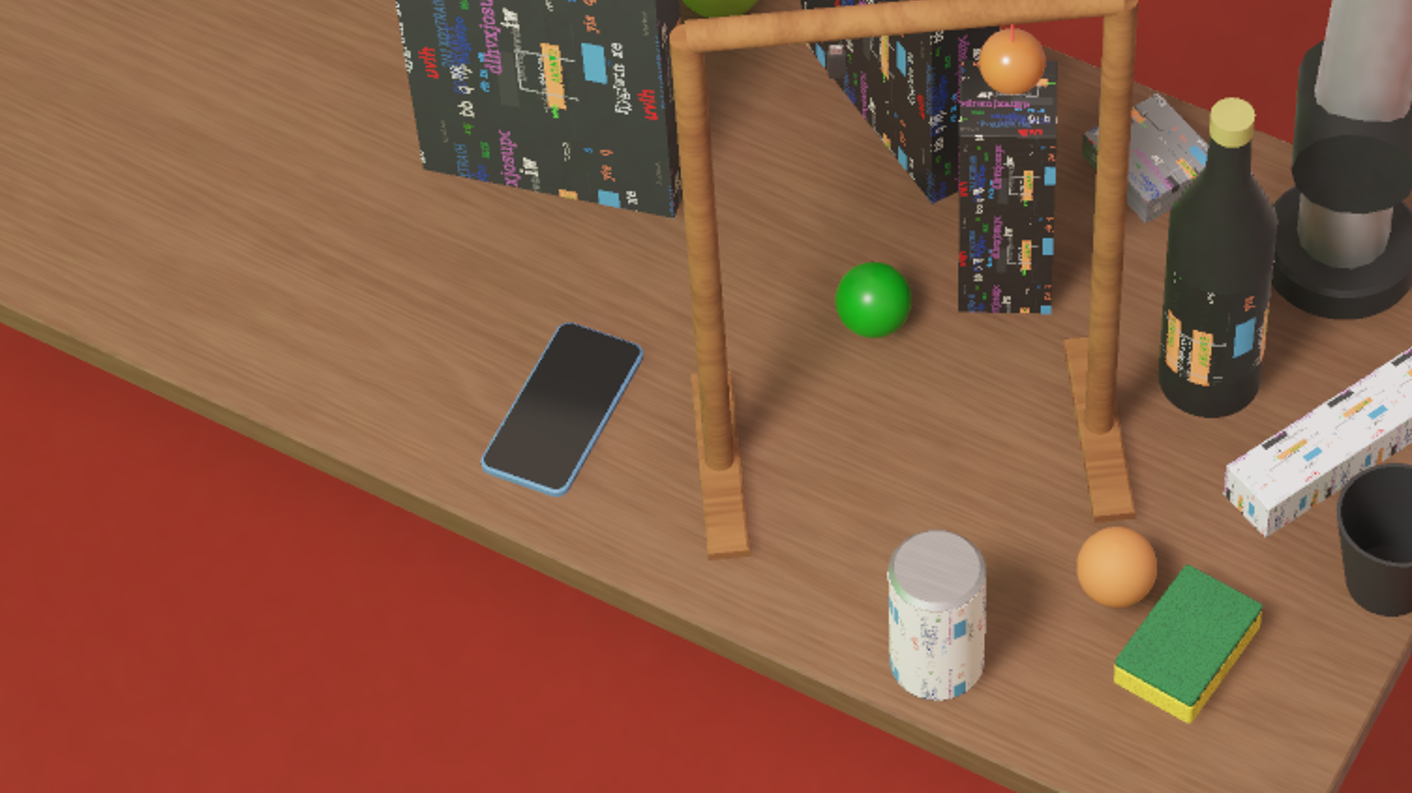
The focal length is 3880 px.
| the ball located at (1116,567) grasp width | 0.05 m. |
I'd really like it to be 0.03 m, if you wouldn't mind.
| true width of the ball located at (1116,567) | 0.05 m. |
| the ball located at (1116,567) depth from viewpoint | 2.7 m. |
